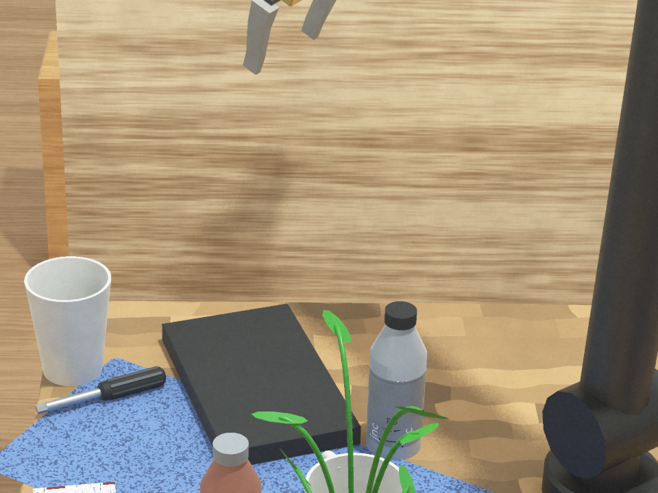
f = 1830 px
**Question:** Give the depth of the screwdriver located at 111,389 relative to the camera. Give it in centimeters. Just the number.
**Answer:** 182

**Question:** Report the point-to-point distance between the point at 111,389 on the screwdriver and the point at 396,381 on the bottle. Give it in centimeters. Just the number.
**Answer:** 30

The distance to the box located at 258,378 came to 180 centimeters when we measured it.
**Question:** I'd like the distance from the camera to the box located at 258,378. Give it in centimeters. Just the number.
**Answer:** 180

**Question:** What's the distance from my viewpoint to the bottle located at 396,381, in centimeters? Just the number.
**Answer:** 168

